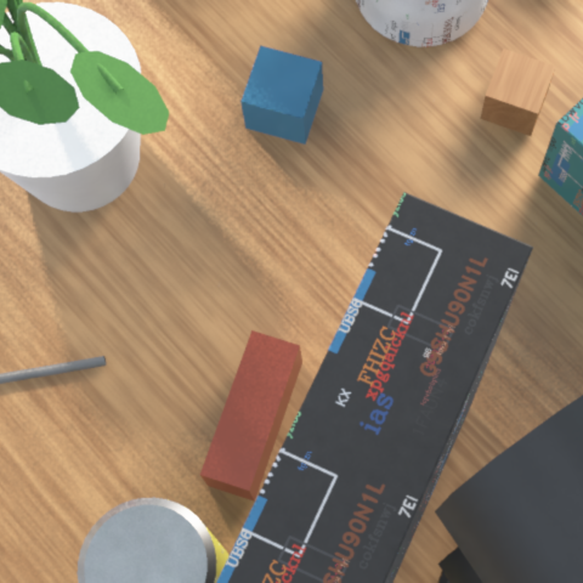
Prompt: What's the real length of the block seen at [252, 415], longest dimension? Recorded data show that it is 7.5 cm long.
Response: 7.5 cm.

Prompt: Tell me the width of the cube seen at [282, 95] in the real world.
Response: Roughly 3.7 cm.

